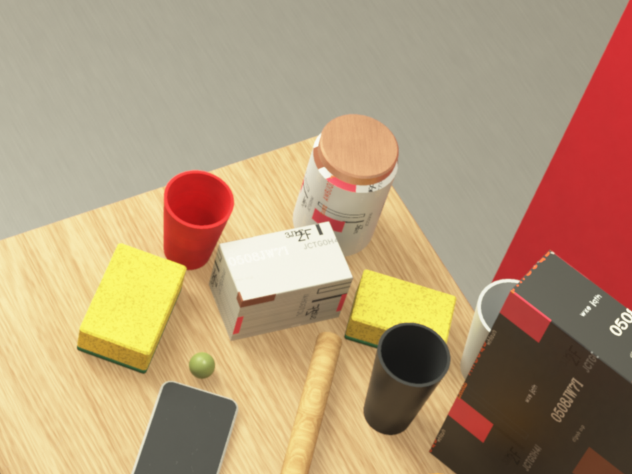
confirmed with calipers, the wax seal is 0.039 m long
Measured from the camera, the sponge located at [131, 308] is 1.69 m away.
